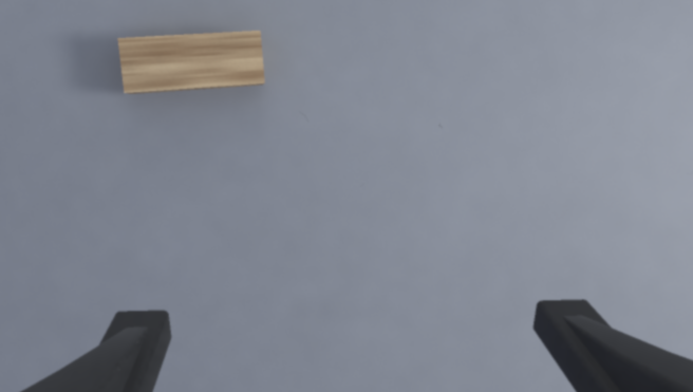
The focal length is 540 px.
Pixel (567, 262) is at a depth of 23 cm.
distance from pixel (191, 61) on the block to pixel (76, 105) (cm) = 4.4
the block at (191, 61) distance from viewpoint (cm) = 17.5
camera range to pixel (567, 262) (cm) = 23
